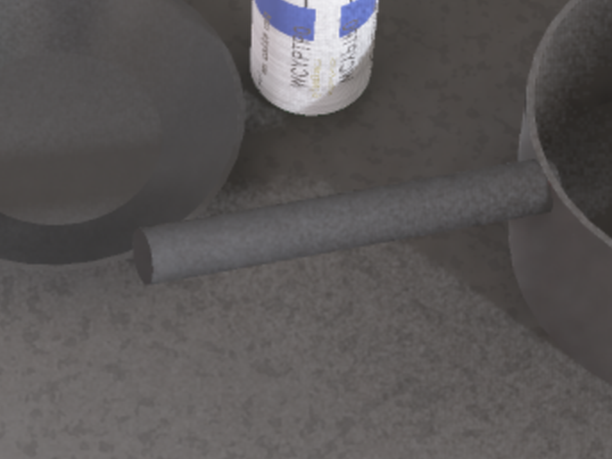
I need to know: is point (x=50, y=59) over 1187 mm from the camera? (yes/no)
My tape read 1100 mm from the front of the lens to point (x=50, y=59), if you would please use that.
no

